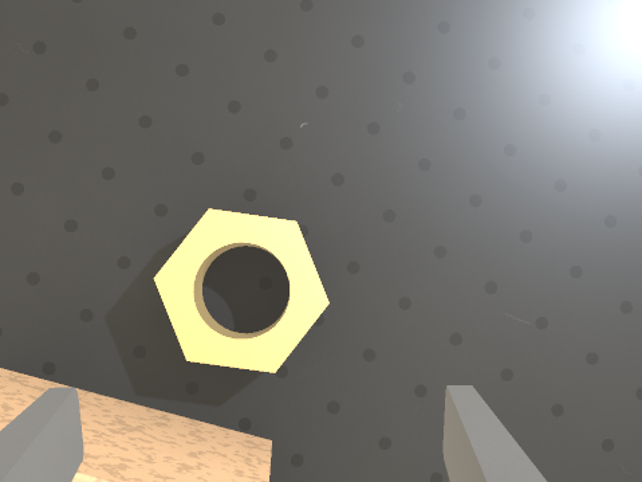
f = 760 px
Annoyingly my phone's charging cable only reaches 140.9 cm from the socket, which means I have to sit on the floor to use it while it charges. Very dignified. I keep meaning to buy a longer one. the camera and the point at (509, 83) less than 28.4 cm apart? Yes.
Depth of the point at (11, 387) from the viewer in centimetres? Approx. 18.7 cm.
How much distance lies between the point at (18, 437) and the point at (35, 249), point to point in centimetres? Approx. 10.8 cm.
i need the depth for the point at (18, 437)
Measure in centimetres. Approx. 11 cm.
